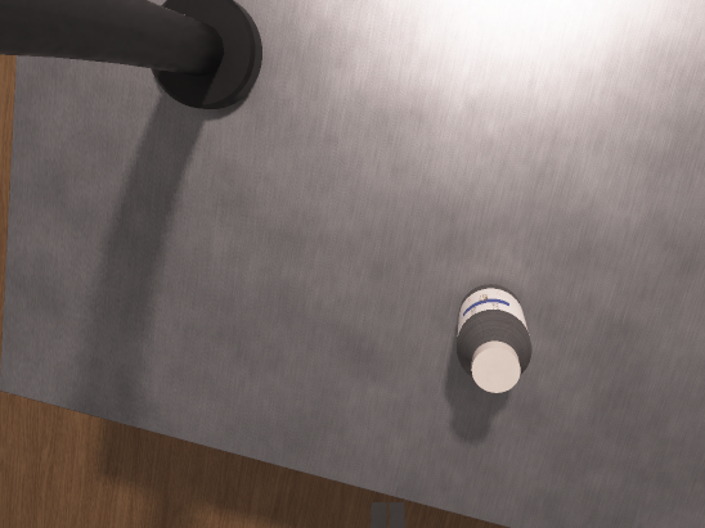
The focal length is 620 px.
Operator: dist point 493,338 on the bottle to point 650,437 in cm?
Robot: about 20.8 cm
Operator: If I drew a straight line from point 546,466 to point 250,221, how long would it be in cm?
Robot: about 32.9 cm
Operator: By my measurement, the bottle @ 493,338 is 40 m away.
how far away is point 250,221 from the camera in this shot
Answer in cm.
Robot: about 53 cm
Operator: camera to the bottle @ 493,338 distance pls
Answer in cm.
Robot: 40 m can't be right. It looks like about 40 cm.
